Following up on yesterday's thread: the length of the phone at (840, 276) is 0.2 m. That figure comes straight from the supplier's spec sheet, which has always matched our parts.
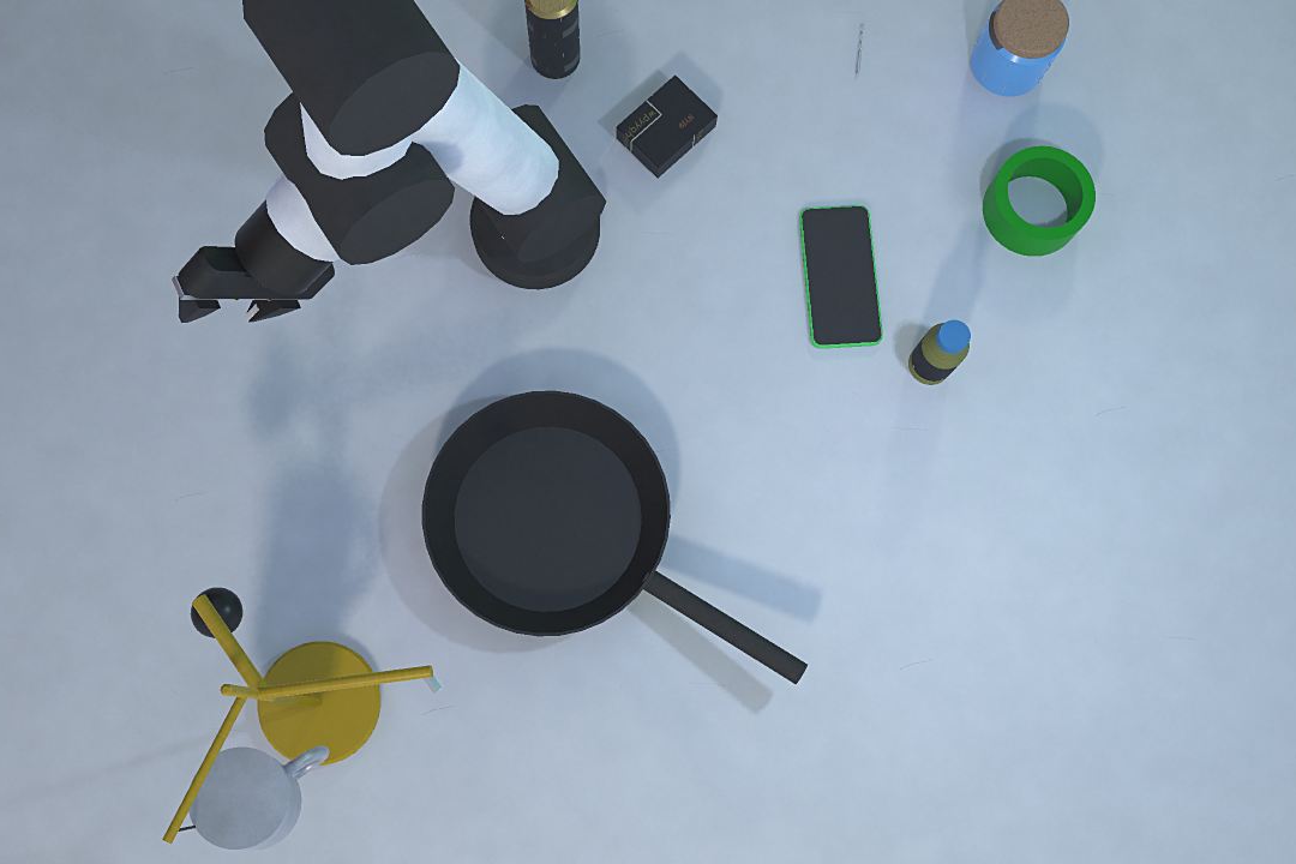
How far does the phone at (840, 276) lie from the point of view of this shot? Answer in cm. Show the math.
Actual size ≈ 20.0 cm (your figure)
Endpoints: (833, 206), (847, 346)
Size in the image = √((847 − 833)² + (346 − 206)²) = 141 px
Focal length ≈ 1380 px
Distance = focal length × actual size ÷ size in the image = 1380 × 20.0 ÷ 141 = 195.7 cm
